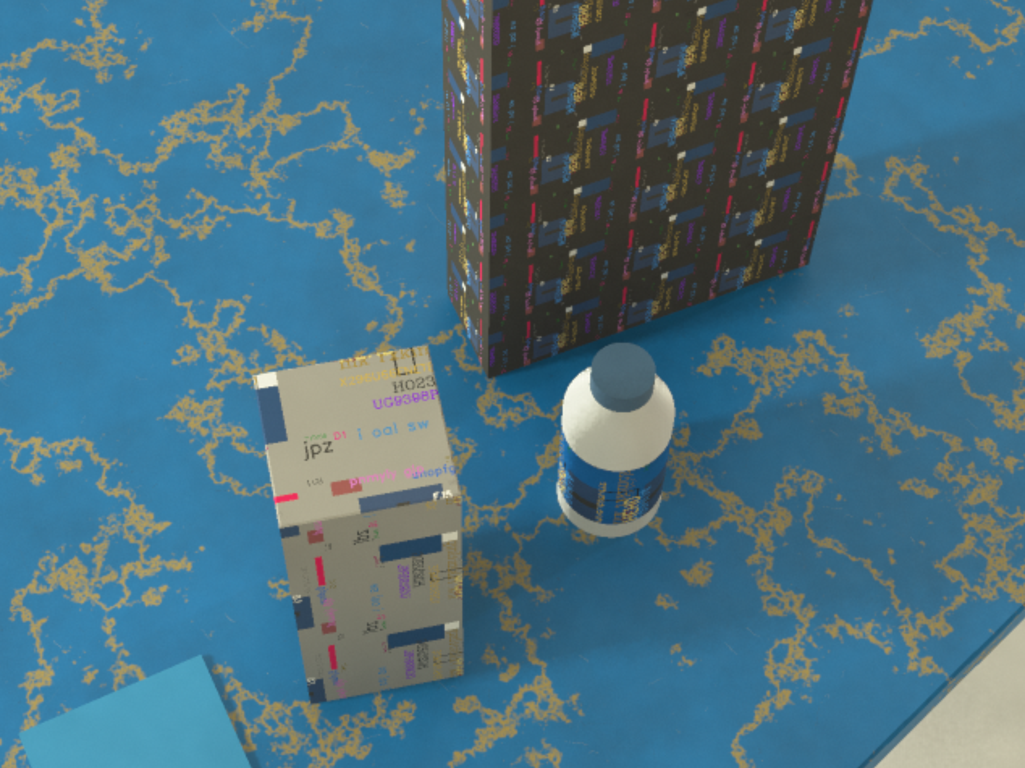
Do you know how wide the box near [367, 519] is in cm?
7.4 cm
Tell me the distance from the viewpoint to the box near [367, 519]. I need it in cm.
90.2 cm
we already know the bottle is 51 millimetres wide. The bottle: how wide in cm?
5.1 cm
